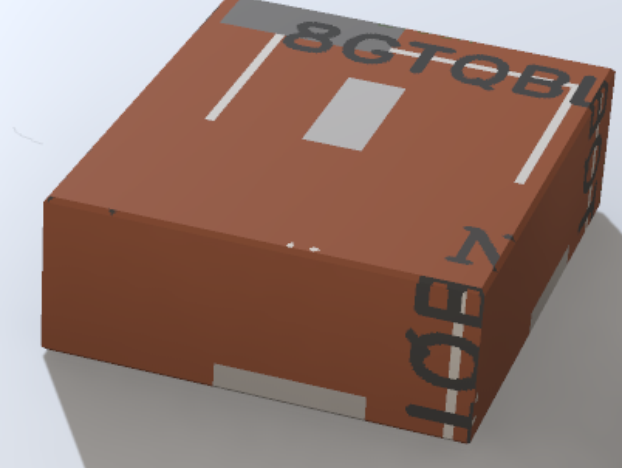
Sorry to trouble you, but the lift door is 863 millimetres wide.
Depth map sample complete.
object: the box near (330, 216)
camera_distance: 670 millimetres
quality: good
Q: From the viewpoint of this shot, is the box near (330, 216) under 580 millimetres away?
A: nope
